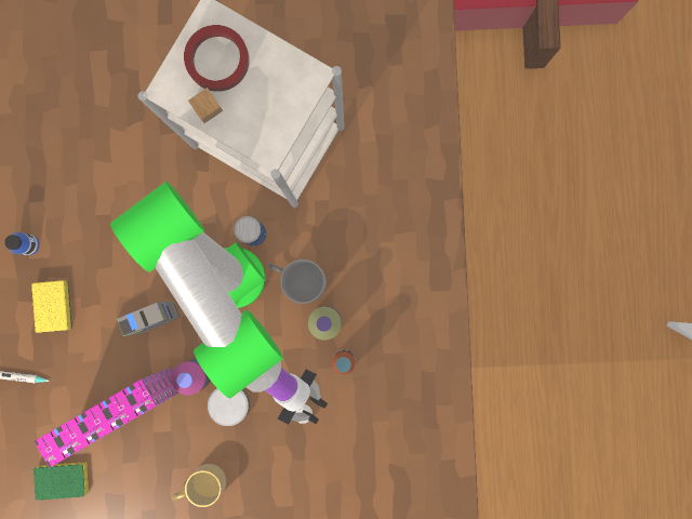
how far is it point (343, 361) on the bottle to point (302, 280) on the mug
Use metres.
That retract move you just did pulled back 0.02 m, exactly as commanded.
0.23 m.
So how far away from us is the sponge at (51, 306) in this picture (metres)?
1.99 m.
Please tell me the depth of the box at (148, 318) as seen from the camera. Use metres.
1.85 m.
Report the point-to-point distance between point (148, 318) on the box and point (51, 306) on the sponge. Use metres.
0.27 m.
